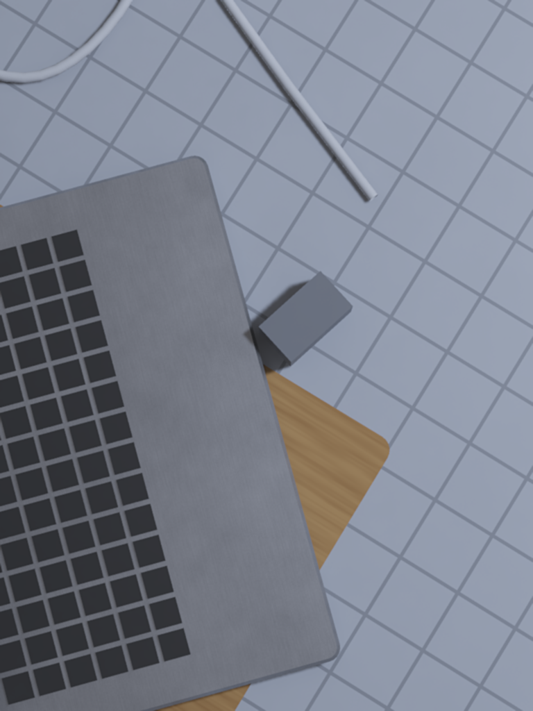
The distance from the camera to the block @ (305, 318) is 1190 mm.
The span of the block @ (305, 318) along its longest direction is 51 mm.
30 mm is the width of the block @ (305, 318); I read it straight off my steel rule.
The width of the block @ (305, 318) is 30 mm.
